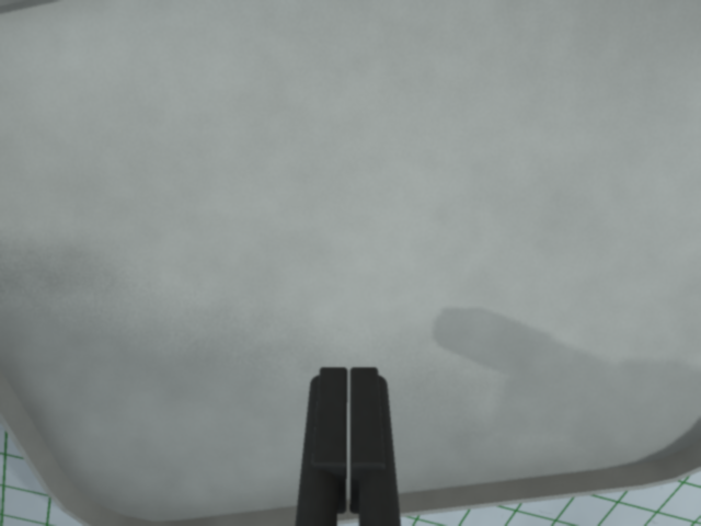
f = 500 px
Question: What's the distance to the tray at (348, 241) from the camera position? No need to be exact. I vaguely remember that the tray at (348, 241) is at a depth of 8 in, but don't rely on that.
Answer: 7 in

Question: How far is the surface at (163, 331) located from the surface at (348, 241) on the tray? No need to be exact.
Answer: 3 in

